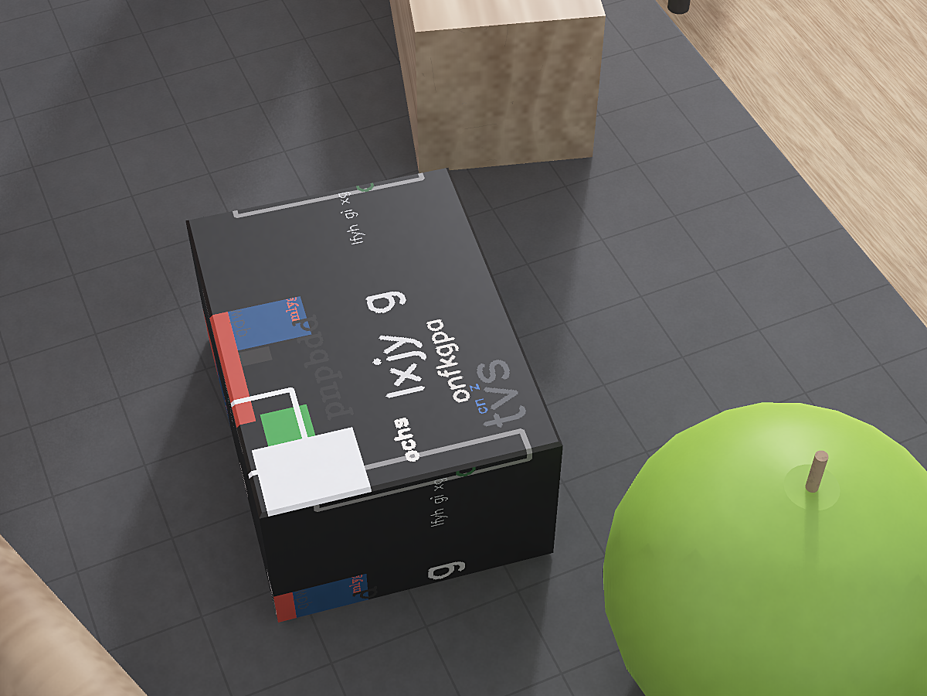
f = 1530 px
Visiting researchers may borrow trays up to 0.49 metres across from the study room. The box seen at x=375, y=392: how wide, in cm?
Roughly 6.7 cm
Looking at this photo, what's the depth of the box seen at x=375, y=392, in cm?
Roughly 33.3 cm
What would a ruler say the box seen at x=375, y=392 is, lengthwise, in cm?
Roughly 9.8 cm
